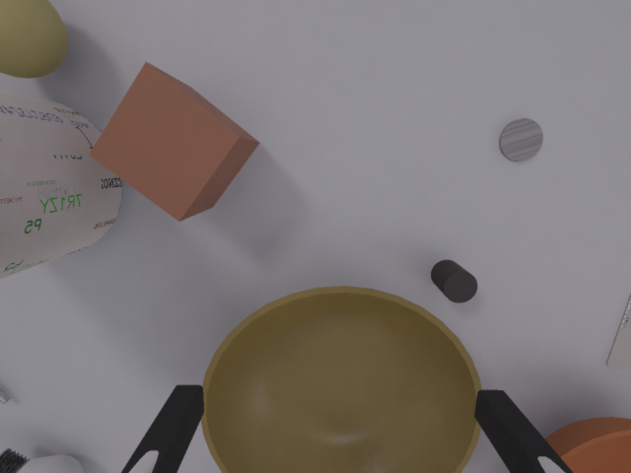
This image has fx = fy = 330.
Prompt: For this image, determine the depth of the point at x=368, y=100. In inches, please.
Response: 6.1

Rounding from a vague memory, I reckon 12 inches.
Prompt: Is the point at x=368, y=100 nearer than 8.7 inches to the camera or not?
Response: Yep

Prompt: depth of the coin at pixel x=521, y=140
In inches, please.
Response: 6.1

